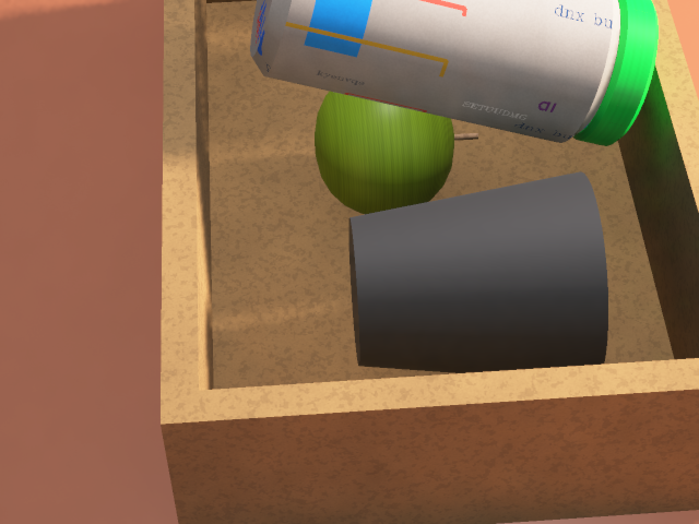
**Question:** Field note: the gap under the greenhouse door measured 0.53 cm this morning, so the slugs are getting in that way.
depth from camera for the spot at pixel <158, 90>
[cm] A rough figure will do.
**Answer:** 70 cm.

